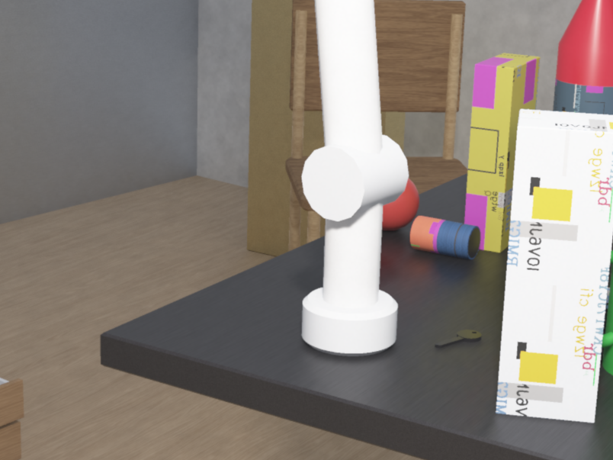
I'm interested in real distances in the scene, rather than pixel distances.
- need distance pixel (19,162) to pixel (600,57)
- Between pixel (19,162) and pixel (600,57), the distance is 313.9 centimetres.
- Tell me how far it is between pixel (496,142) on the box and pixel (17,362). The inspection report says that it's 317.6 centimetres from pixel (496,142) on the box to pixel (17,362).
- The direct distance between pixel (496,142) on the box and pixel (17,362) works out to 317.6 centimetres.
